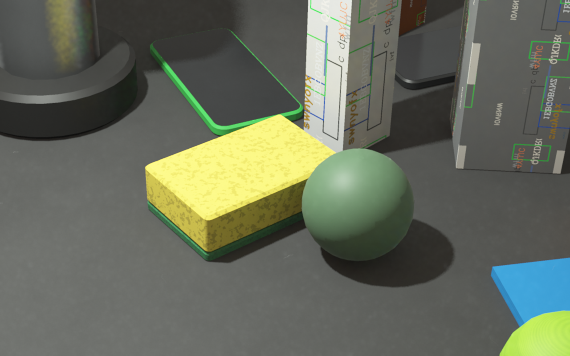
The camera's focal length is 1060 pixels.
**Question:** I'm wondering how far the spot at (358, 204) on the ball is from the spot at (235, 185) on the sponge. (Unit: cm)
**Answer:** ~8.6 cm

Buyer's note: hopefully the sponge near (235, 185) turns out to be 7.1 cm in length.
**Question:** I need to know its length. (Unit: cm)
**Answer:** Approximately 11.9 cm.

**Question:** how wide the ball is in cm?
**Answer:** 6.5 cm wide.

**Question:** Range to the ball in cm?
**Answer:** I'd say 59.9 cm.

